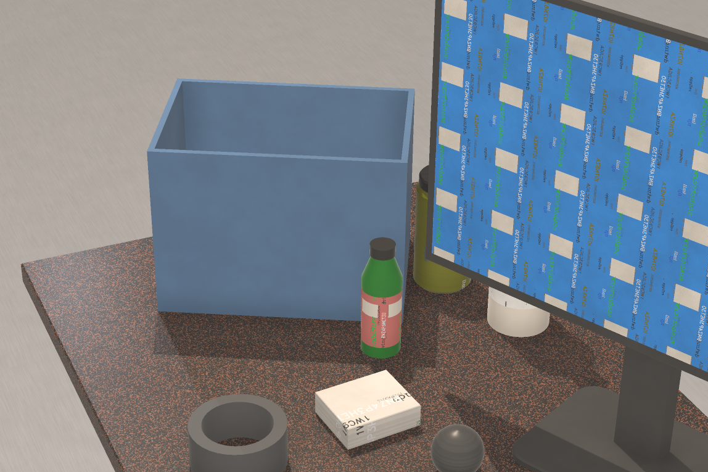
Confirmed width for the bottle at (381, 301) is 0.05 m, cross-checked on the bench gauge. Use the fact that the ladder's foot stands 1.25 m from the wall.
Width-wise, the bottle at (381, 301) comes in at 0.05 m.
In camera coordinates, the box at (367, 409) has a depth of 1.81 m.
